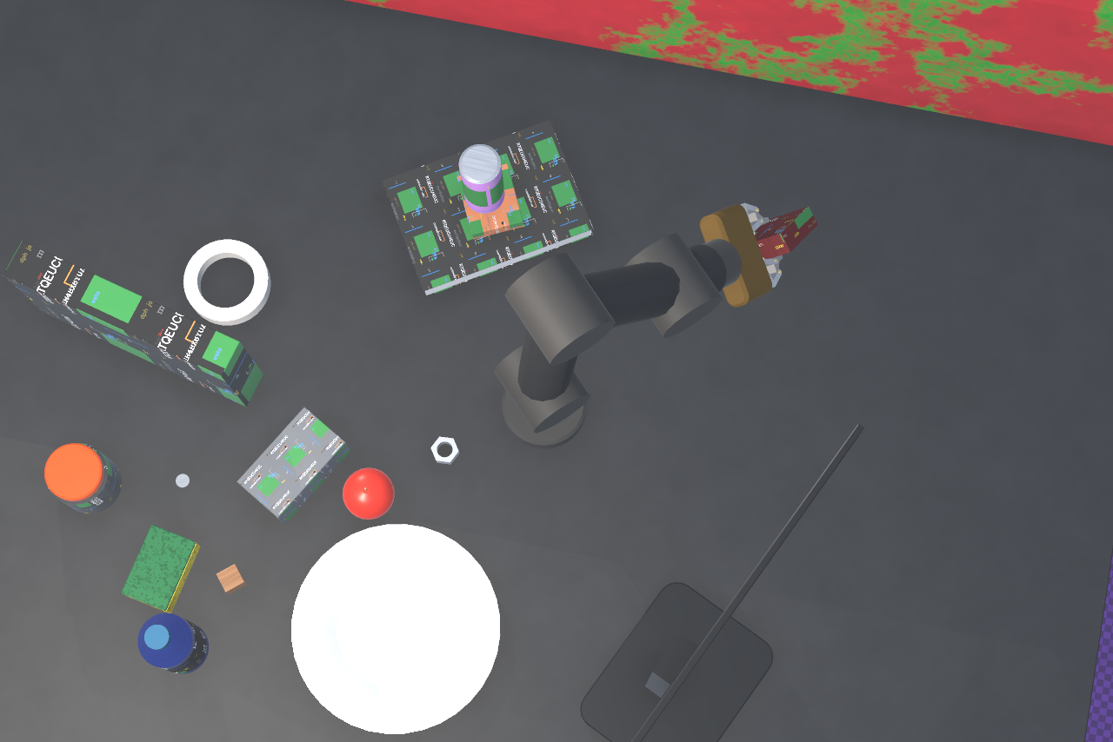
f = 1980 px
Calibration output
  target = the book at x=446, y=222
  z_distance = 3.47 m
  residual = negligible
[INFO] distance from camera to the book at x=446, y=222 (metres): 3.47
